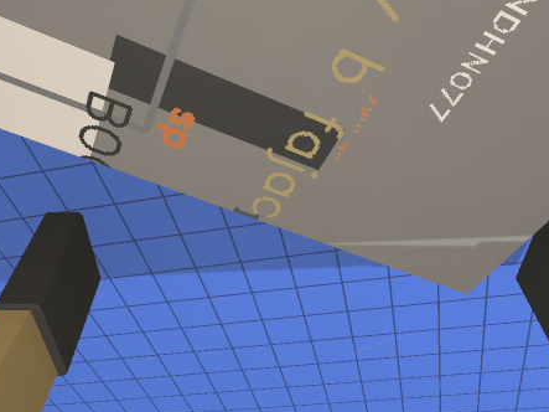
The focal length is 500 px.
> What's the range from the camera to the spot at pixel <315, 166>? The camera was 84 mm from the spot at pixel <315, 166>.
84 mm
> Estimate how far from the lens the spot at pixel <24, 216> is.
112 mm
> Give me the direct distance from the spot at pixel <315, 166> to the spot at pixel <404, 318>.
64 mm
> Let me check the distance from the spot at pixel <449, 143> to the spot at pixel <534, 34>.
19 mm
